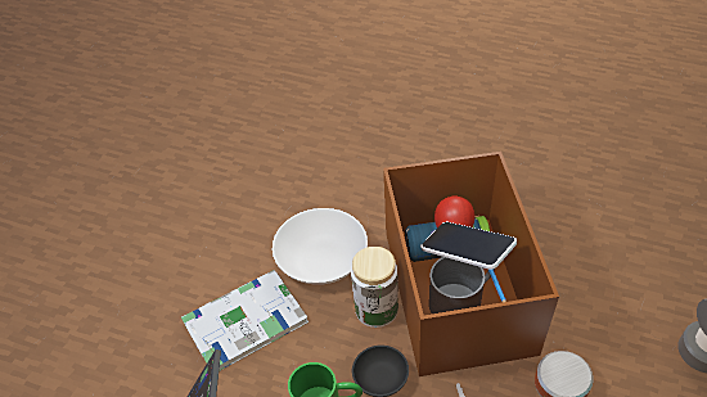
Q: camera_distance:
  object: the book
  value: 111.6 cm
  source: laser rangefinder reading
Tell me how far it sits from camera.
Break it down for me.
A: Depth: about 111.6 cm (given)
There's nothing to calculate: the depth is 111.6 cm.
